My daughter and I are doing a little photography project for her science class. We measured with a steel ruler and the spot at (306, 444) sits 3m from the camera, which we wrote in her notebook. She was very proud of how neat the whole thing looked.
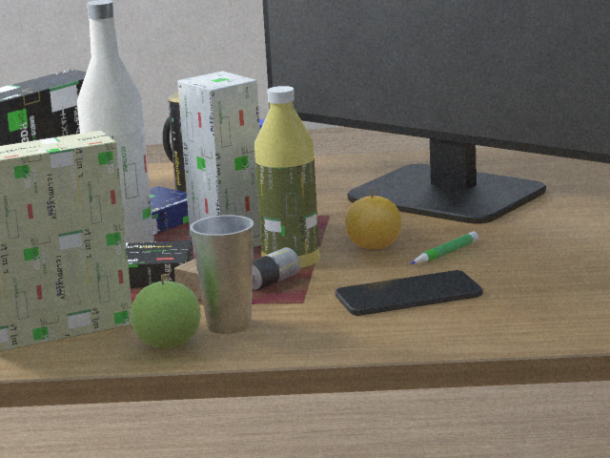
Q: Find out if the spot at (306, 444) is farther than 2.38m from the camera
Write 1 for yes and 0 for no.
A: 1
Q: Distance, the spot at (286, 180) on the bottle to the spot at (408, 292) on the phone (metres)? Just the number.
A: 0.2
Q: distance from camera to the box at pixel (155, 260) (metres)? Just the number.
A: 1.82
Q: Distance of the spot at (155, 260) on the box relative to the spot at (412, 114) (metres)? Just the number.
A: 0.44
